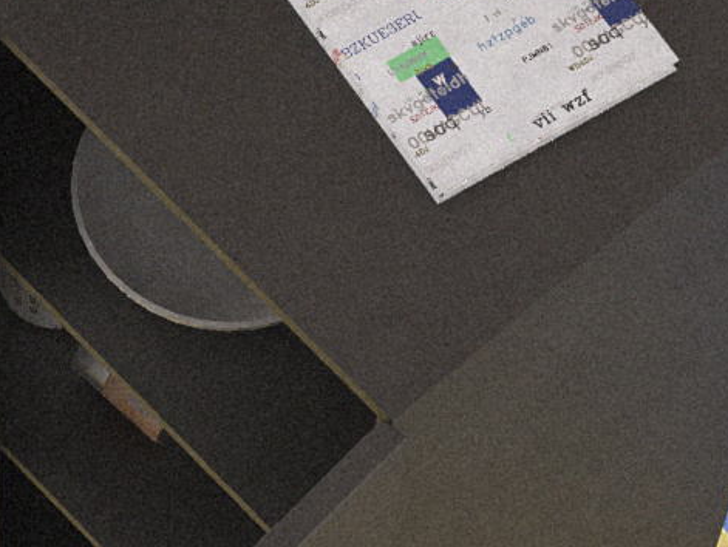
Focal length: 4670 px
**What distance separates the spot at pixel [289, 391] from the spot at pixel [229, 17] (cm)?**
approx. 23 centimeters

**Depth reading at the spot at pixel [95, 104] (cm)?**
approx. 197 centimeters

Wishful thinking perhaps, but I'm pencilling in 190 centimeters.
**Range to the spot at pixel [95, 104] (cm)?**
approx. 197 centimeters

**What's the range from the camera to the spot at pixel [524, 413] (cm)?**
approx. 206 centimeters

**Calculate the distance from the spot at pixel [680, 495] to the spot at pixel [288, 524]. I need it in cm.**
approx. 54 centimeters

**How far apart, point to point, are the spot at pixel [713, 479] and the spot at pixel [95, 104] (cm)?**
approx. 57 centimeters

